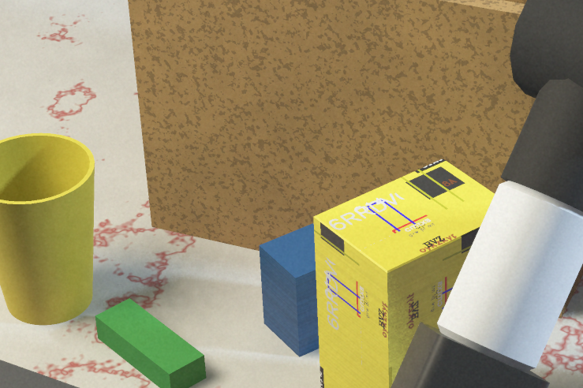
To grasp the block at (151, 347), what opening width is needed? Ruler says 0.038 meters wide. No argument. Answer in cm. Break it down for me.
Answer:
Real size = 3.8 cm (as stated)
So the width is 3.8 cm.
